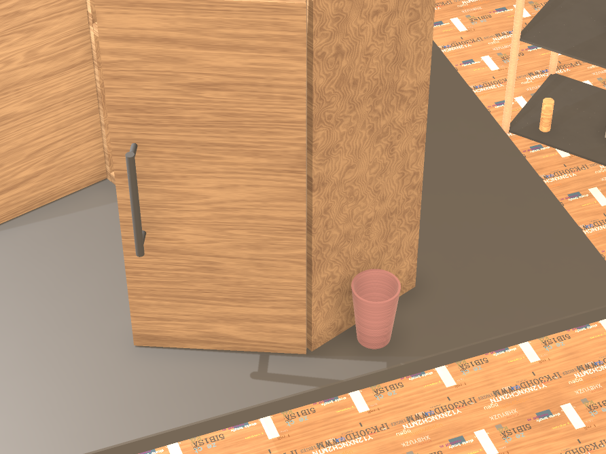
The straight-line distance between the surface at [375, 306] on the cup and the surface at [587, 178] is 1.73 metres.
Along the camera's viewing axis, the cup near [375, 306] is 1.94 metres out.
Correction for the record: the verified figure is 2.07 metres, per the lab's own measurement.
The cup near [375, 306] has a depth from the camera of 2.07 metres.
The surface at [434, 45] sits 2.73 metres from the camera.
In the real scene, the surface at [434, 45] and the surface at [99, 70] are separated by 0.73 metres, point to point.
